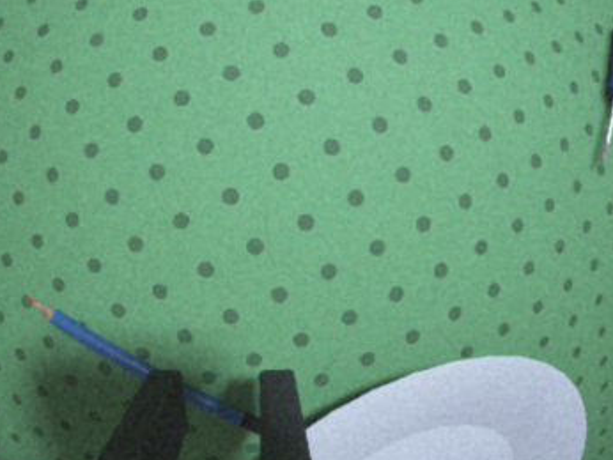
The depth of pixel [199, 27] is 0.131 m.
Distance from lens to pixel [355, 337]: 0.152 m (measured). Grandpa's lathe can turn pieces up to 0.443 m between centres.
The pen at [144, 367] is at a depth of 0.14 m.
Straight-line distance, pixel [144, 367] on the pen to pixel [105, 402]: 0.035 m.
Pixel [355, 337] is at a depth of 0.152 m.
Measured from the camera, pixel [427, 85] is 0.142 m away.
